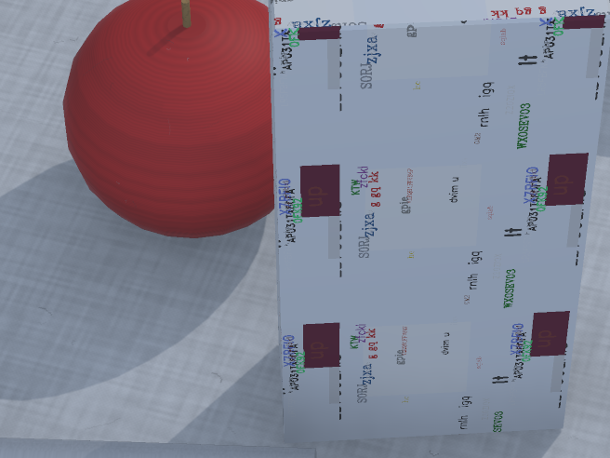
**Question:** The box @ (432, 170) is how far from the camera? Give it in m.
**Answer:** Roughly 0.599 m.

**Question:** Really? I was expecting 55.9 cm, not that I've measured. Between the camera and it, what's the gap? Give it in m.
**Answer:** Roughly 0.599 m.

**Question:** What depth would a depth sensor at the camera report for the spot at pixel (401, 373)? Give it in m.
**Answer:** Roughly 0.664 m.

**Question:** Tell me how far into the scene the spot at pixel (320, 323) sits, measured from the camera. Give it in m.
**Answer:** Roughly 0.645 m.

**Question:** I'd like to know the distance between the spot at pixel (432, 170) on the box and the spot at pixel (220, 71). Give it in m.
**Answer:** Roughly 0.114 m.

